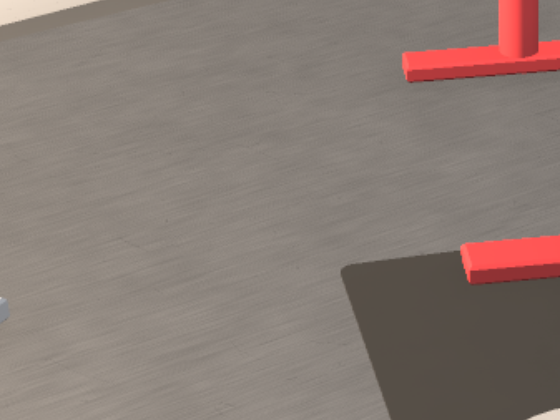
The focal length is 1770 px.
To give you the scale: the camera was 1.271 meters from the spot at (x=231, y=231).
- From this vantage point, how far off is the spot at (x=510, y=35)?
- The distance between the lens and the spot at (x=510, y=35) is 1.48 meters.
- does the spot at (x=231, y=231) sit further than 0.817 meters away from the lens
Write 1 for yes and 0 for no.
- 1
